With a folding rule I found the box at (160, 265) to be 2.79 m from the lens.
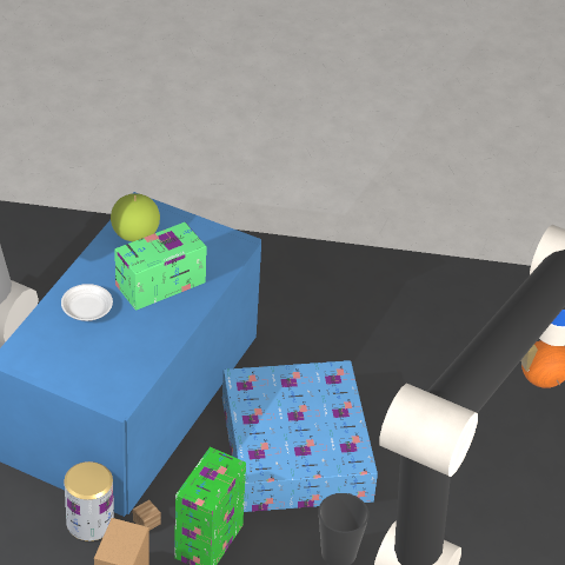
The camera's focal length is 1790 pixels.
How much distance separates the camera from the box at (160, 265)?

2.79 m

